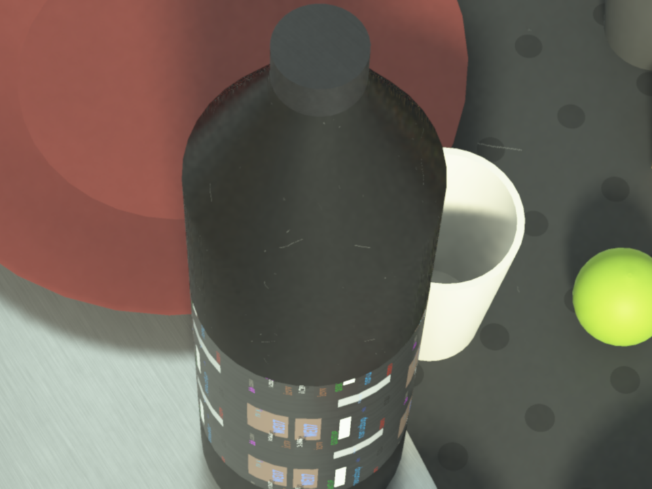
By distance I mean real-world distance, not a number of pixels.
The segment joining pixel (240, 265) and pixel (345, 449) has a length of 154 mm.
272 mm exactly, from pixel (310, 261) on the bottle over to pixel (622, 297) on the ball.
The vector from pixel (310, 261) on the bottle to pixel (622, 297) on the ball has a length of 272 mm.
